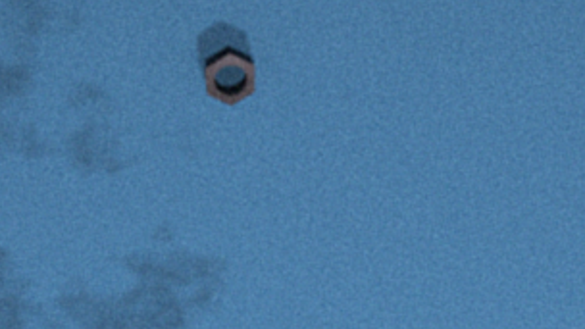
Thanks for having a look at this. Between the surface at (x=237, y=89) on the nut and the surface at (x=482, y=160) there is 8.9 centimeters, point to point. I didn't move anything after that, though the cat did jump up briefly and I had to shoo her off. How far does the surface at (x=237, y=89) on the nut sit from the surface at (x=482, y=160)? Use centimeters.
8.9 centimeters
